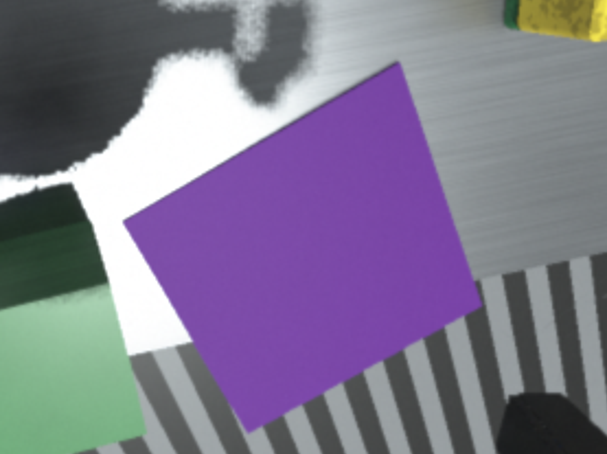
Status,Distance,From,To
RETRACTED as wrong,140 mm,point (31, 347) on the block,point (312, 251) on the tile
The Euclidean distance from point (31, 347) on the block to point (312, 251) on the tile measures 109 mm.
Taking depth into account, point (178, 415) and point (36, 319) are 102 mm apart.
